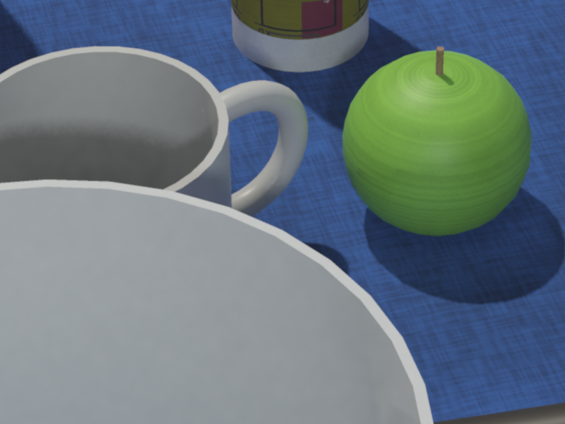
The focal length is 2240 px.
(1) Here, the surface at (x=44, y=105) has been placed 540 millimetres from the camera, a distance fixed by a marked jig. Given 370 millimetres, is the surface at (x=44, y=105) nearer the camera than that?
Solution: No.
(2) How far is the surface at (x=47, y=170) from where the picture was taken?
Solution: 553 millimetres.
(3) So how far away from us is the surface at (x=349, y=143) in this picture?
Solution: 552 millimetres.
